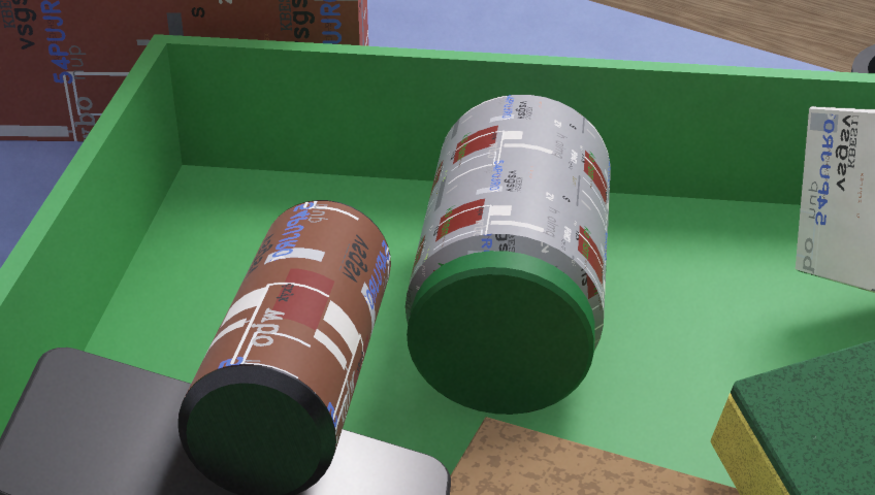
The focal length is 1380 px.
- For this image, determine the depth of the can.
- 45.3 centimetres or so.
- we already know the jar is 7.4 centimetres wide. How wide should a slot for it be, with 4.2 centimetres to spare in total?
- It works out to 11.6 centimetres.
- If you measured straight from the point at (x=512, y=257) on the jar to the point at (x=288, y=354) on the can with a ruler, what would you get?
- Straight line: 11 centimetres.
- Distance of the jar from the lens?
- 50.5 centimetres from the camera.
